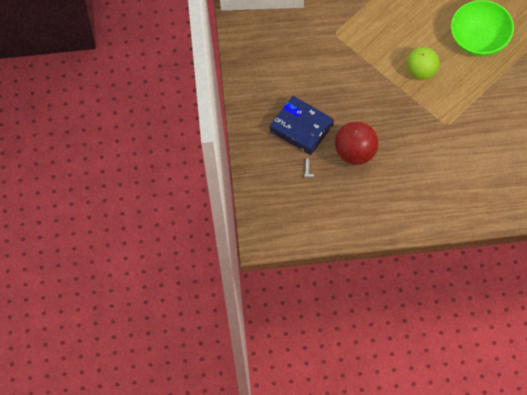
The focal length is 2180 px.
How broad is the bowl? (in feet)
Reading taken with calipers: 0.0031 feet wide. 0.0031 feet can't be right. It looks like about 0.4 feet.
